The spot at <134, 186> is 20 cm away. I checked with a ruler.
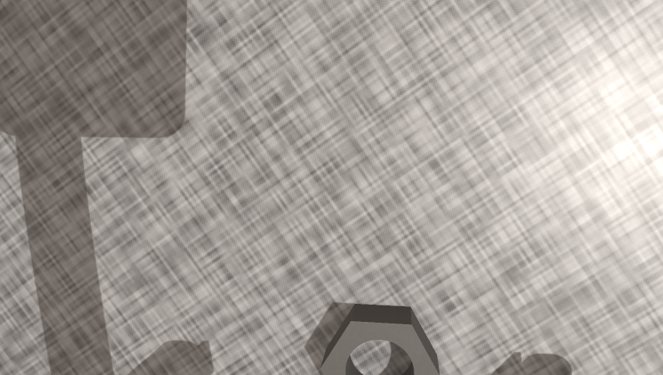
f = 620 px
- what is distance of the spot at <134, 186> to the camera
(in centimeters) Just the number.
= 20
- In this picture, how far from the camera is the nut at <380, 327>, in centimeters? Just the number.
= 18.1
